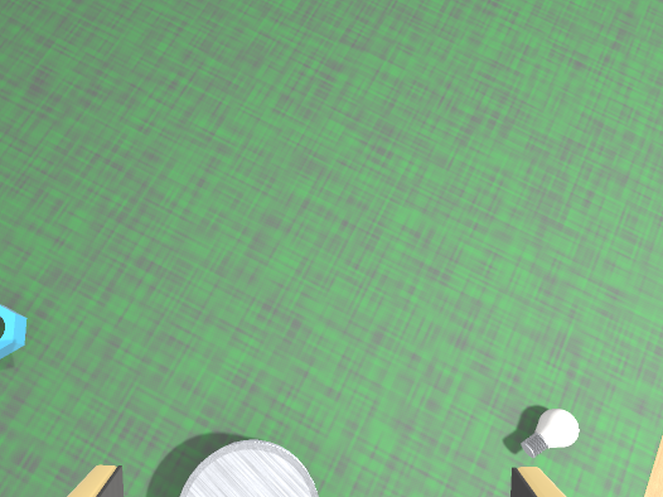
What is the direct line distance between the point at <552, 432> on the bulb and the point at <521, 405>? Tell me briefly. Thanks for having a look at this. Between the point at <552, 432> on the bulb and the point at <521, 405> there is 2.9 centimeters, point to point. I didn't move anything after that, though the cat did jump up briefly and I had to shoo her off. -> It comes to 2.9 centimeters.
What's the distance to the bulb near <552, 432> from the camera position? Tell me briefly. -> That's 35.7 centimeters.
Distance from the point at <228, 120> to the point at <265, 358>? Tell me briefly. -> Straight line: 18.8 centimeters.
